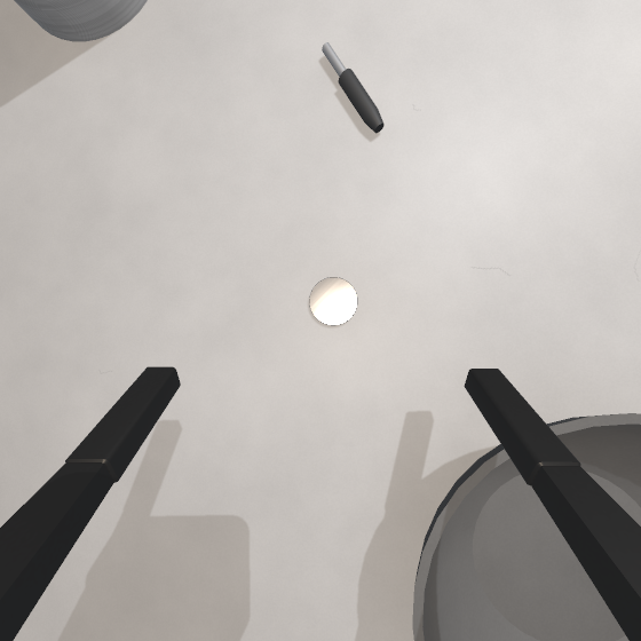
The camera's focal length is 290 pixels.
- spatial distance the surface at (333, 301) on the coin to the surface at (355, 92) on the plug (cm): 9.1
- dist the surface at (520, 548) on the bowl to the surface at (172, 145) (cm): 23.4
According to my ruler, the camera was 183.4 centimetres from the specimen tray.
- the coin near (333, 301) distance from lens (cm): 12.9
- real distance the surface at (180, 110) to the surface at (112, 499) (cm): 19.2
